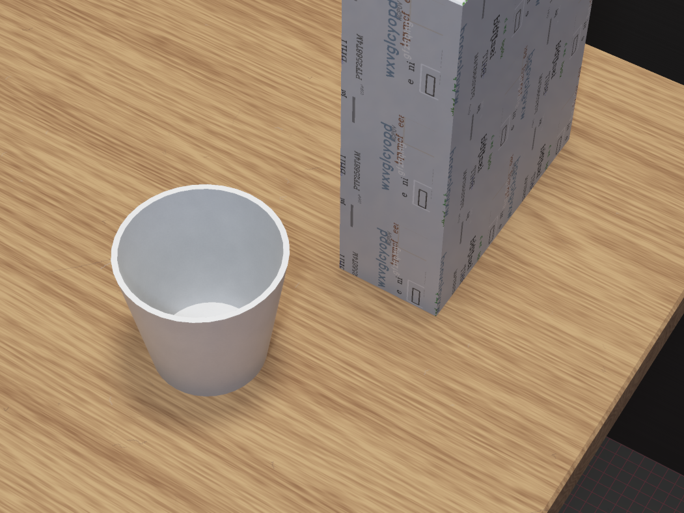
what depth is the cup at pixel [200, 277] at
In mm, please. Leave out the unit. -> 871
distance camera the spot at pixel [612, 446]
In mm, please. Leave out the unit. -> 1873
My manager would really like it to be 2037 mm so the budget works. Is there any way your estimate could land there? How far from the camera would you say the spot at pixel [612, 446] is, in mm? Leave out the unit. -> 1873
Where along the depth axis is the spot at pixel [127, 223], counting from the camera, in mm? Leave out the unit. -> 817
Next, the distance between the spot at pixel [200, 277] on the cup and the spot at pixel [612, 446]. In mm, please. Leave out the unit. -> 1093
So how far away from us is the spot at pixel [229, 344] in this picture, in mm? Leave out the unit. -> 805
